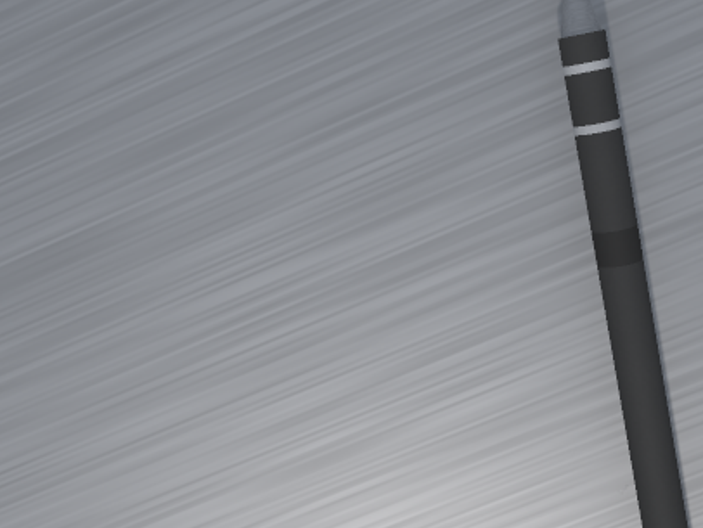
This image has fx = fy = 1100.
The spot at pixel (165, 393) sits 225 mm from the camera.
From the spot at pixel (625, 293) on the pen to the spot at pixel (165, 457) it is 98 mm.
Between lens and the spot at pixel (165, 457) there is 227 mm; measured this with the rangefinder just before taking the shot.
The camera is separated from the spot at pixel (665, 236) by 210 mm.
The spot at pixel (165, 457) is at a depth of 227 mm.
